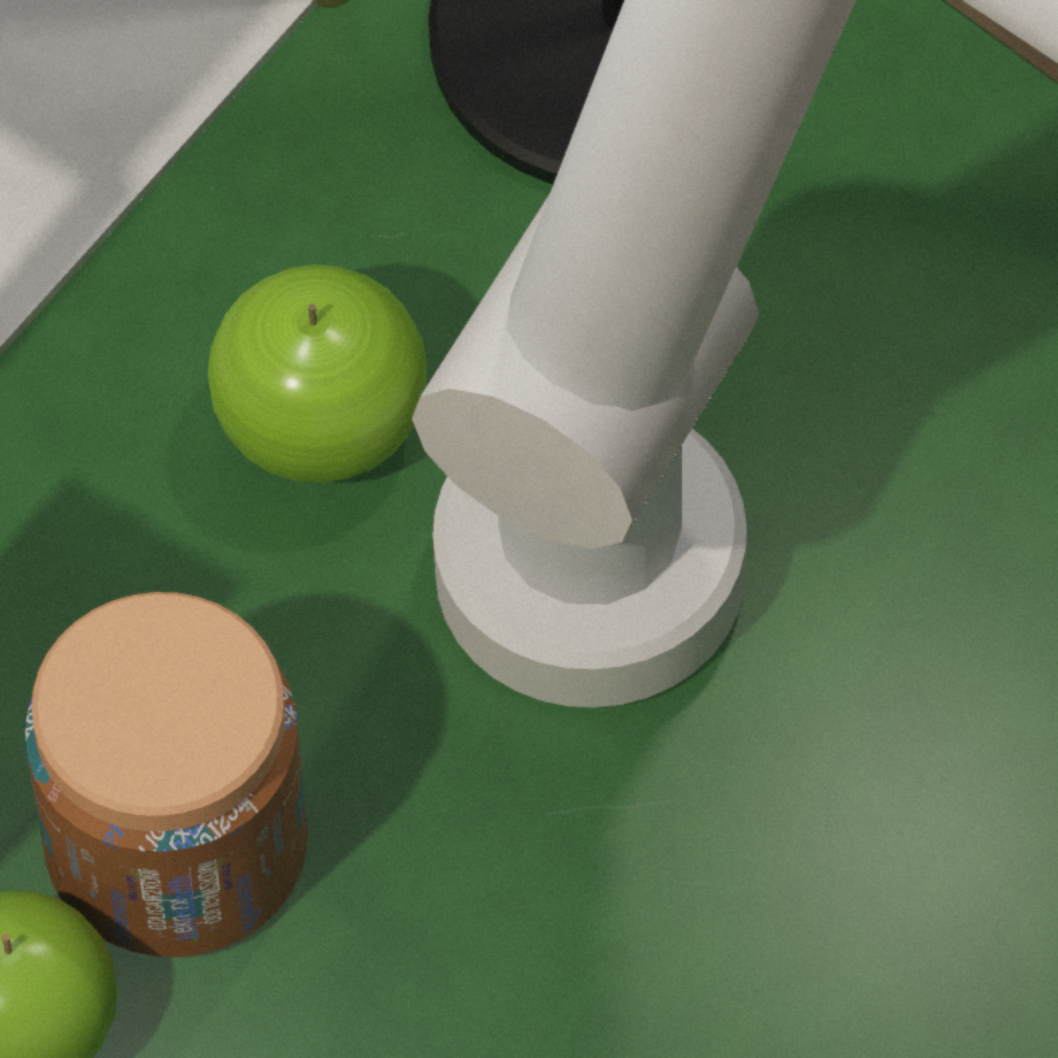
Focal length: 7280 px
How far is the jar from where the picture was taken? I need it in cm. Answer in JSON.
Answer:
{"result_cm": 229}
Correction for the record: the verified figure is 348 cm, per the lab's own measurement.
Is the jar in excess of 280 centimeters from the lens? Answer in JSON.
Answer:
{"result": true}
